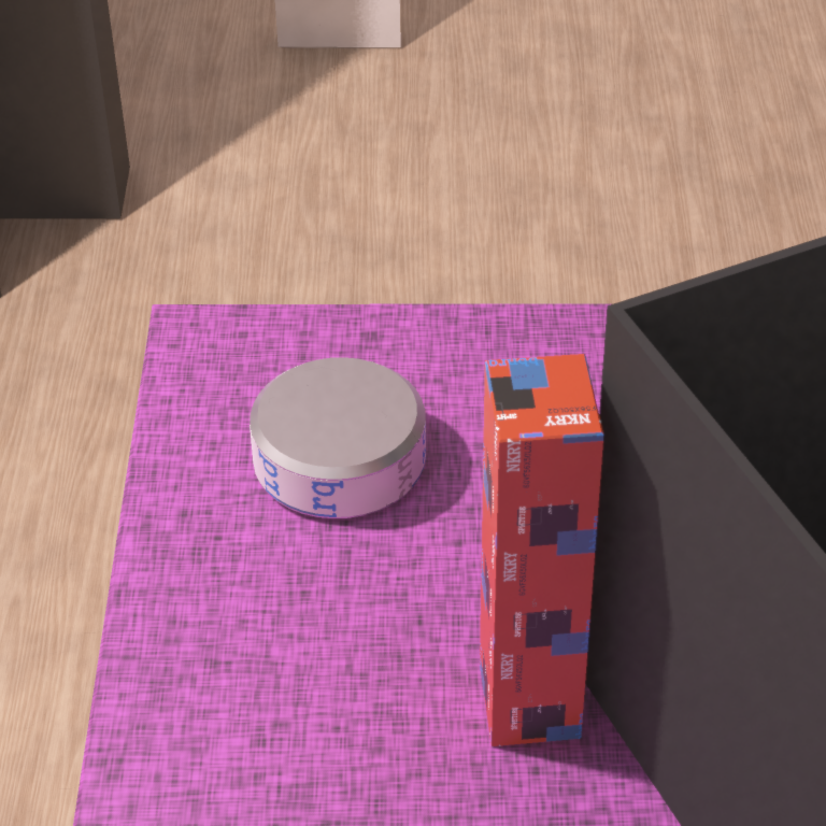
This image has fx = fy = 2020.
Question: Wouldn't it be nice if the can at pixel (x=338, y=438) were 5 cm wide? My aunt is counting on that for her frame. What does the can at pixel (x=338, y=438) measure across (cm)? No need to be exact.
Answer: Approximately 8 cm

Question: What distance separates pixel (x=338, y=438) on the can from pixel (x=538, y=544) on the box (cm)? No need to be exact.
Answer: Approximately 20 cm

